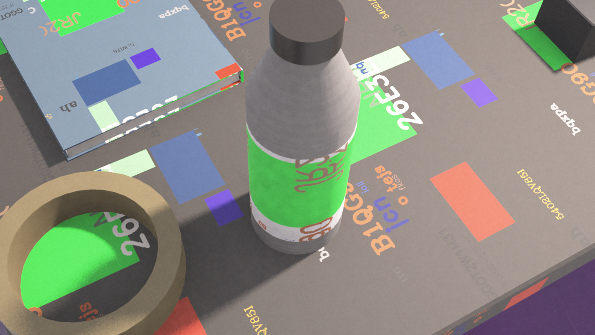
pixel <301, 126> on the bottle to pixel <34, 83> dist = 22 centimeters
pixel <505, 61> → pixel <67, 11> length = 29.7 centimeters
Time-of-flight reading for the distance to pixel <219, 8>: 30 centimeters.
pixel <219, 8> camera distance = 30 centimeters
